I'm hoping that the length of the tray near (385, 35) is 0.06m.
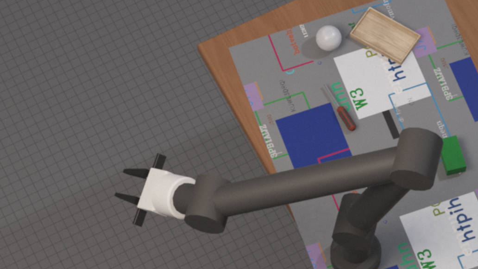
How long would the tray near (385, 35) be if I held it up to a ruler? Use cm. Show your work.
Distance from the camera ≈ 336.4 cm
Endpoints: (359, 21), (411, 50)
Size in the image = √((411 - 359)² + (50 - 21)²) = 60 px
Focal length ≈ 1820 px
Actual size = distance from the camera × size in the image / focal length = 336.4 × 60 / 1820 = 11.1 cm
